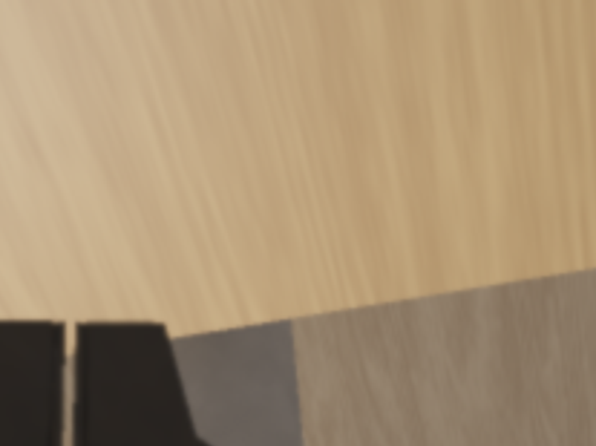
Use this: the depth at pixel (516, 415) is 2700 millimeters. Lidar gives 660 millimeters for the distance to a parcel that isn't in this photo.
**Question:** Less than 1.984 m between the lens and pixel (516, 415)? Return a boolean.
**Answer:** false

